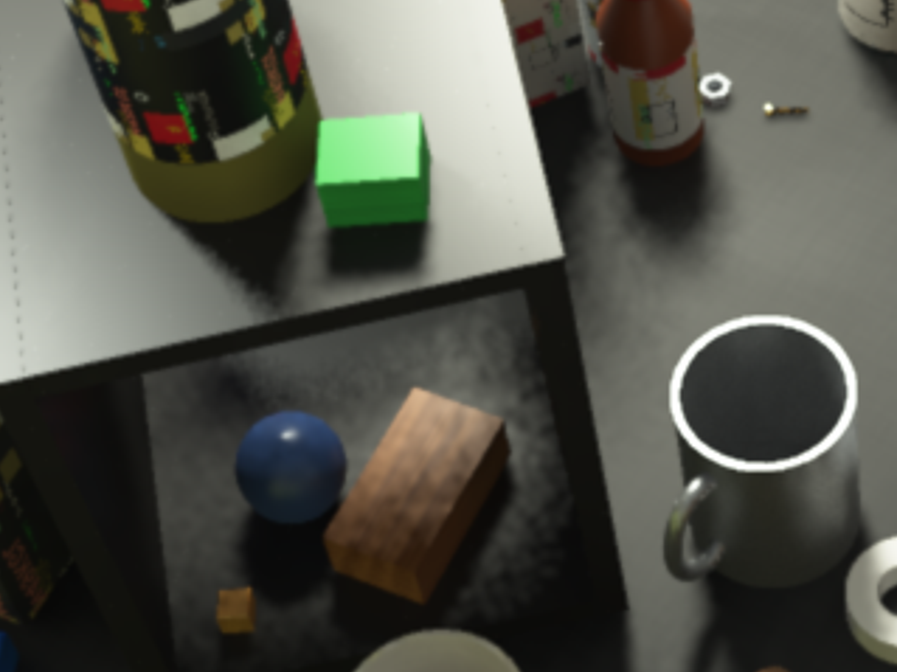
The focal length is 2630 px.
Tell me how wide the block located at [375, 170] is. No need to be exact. About 5cm.
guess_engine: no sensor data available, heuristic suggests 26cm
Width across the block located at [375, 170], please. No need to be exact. 5cm
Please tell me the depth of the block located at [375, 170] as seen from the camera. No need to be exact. Estimated at 111cm.
